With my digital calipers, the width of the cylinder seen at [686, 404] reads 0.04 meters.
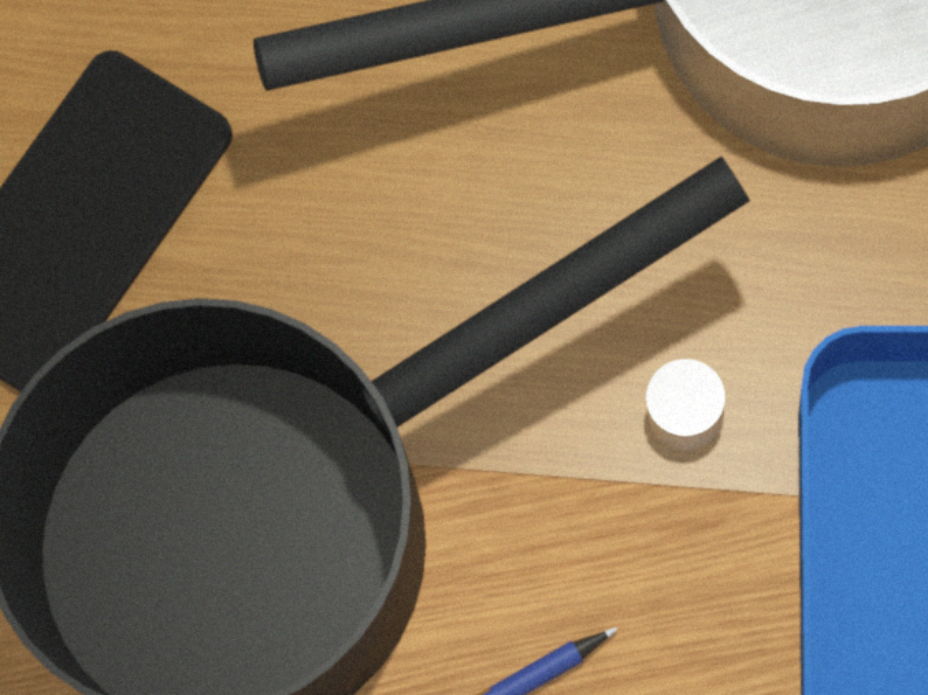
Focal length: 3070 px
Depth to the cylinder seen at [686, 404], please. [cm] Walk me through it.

Real size ≈ 4.0 cm (as stated)
Edges: (648, 404), (723, 404)
Size in the image = 723 - 648 = 75 px
Depth = focal length · real size / size in the image = 3070 · 4.0 / 75 = 163.7 cm
